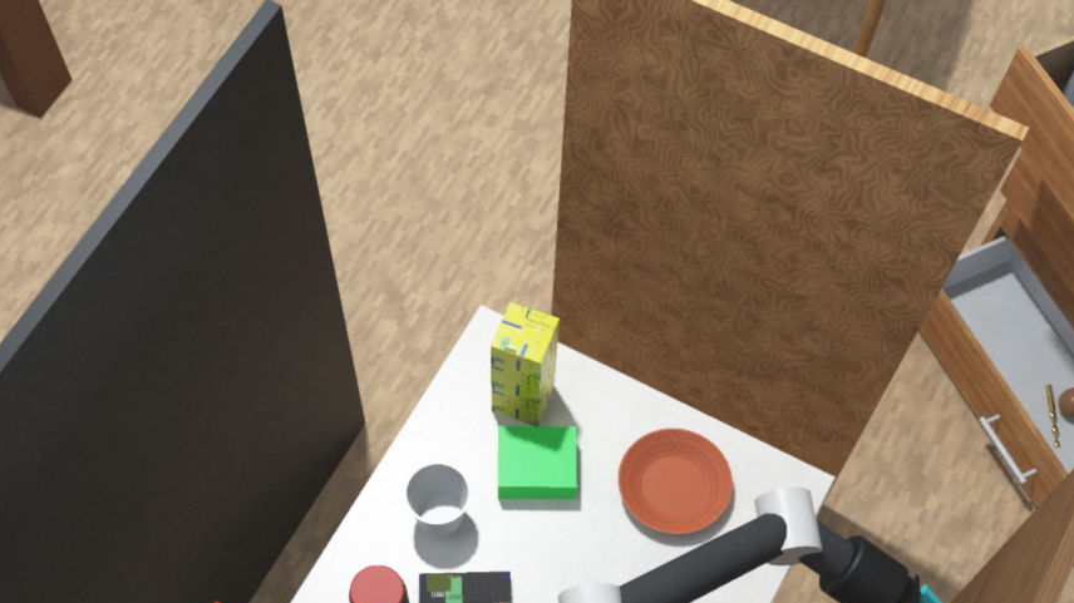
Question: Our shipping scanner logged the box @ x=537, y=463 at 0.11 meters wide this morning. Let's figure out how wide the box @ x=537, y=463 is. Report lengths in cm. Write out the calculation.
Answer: Actual size = 11.0 cm (as stated)
Answer: 11.0 cm
